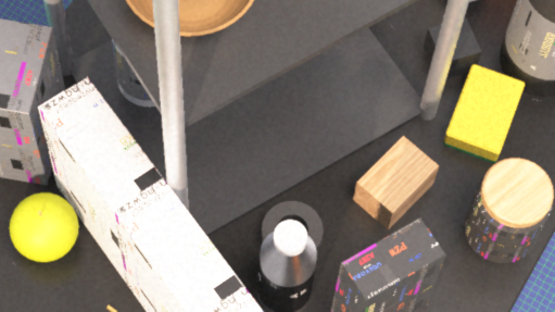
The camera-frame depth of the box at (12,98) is 1.4 metres.
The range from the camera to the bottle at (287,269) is 1.4 metres.
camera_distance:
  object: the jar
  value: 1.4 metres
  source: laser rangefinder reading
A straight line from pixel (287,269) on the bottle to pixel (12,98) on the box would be 0.3 metres long.
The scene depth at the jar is 1.4 metres.
